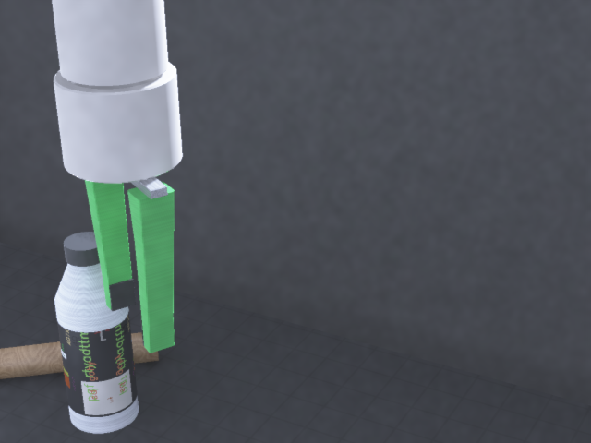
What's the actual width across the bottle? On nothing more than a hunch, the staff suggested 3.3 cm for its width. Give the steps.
Depth ≈ 82.3 cm
Endpoints: (59, 336), (129, 327)
Size in pixels = √((129 − 59)² + (336 − 327)²) = 71 px
Focal length ≈ 1110 px
Physical size = depth × size in pixels / focal length = 82.3 × 71 / 1110 = 5.3 cm
